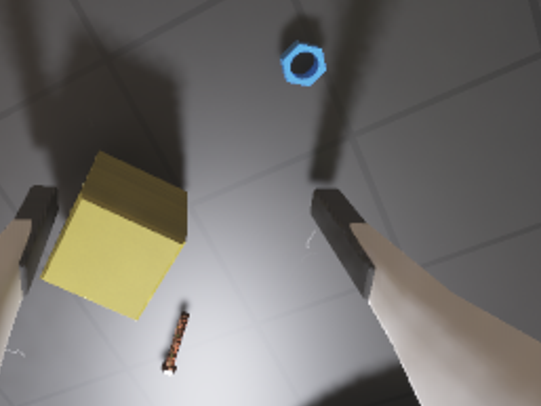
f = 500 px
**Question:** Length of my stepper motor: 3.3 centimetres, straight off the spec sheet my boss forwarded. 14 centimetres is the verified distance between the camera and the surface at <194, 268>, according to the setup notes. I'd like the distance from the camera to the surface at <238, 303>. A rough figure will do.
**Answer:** 15 centimetres from the camera.

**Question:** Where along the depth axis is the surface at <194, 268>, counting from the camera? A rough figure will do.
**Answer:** 14 centimetres, going by the figure you gave.

